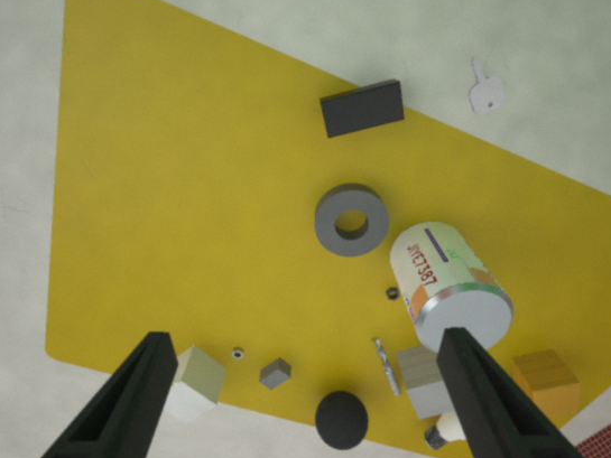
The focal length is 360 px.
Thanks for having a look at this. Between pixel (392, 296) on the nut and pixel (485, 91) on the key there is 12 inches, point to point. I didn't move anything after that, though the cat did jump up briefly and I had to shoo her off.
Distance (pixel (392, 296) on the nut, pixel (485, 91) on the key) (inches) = 12
